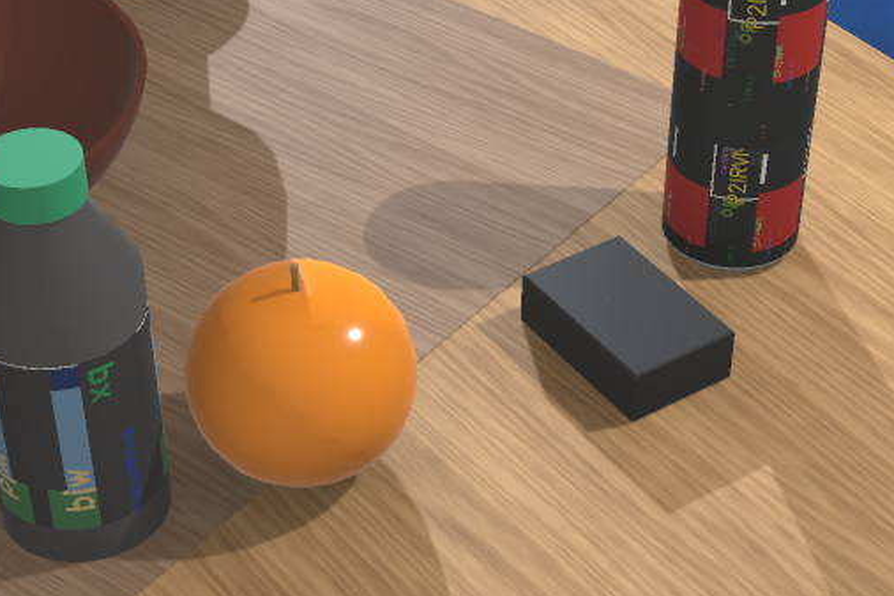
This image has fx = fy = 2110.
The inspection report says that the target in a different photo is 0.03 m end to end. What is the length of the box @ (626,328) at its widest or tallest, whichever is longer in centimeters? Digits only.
7.1
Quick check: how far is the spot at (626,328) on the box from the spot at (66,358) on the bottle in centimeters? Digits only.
20.8
